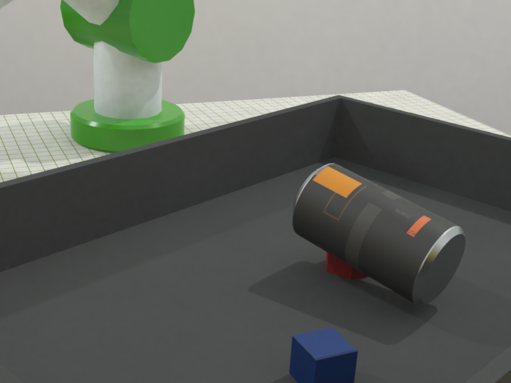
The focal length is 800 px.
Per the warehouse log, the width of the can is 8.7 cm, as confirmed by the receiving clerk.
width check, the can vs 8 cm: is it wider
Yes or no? yes
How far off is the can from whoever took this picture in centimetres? 79.9 cm
